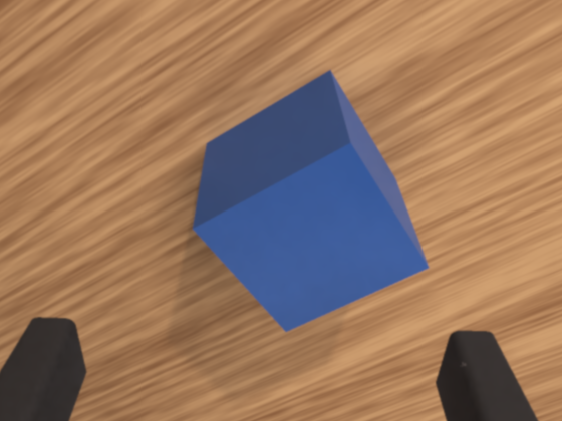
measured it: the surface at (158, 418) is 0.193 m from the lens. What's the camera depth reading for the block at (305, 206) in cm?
10.2
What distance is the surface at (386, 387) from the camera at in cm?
18.7
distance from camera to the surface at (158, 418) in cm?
19.3
